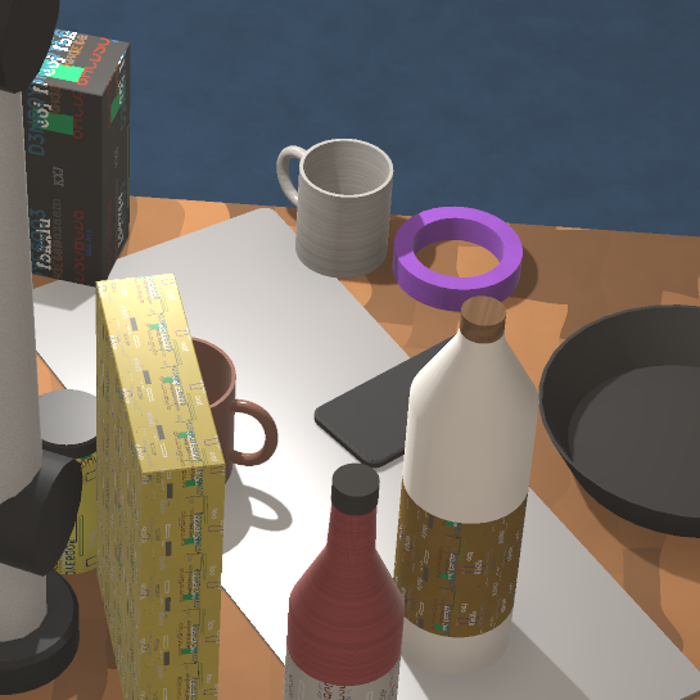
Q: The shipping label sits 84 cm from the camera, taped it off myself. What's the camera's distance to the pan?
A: Roughly 242 cm from the viewpoint.
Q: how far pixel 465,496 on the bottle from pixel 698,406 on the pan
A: I'd say 40 cm.
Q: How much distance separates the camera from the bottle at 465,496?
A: About 209 cm.
